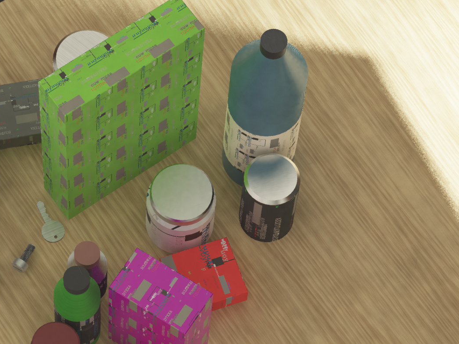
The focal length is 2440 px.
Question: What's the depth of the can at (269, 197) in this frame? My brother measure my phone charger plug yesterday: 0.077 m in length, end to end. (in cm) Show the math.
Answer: True size ≈ 6.5 cm
Opposite edges: (241, 193), (296, 202)
Apparent size = √((296 − 241)² + (202 − 193)²) = 56 px
Depth = focal length × true size ÷ apparent size = 2440 × 6.5 ÷ 56 = 283.2 cm
